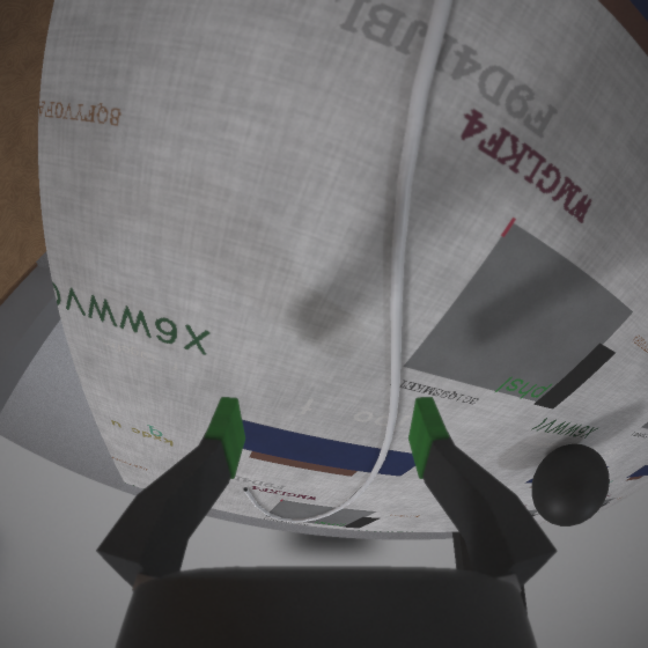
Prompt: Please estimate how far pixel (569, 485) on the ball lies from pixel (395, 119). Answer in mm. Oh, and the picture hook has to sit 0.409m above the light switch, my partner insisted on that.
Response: 243 mm

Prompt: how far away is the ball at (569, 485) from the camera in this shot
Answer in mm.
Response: 168 mm

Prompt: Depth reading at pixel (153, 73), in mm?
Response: 66 mm

